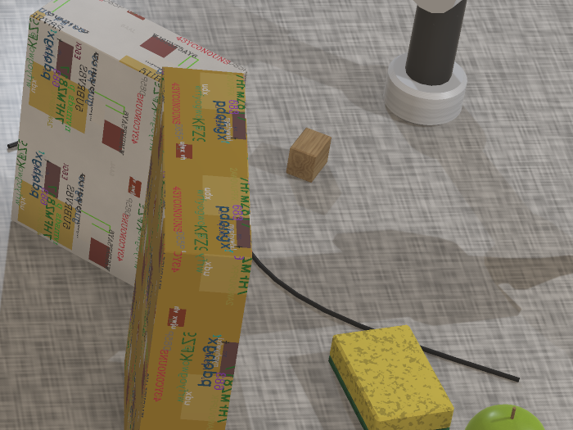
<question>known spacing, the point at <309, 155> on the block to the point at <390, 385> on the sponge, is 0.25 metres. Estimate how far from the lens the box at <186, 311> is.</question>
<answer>approximately 1.79 metres</answer>
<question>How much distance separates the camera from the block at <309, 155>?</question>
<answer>approximately 2.23 metres</answer>
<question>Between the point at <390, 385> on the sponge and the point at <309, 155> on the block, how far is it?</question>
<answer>0.25 metres</answer>
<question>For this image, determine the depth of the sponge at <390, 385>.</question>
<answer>approximately 2.04 metres</answer>
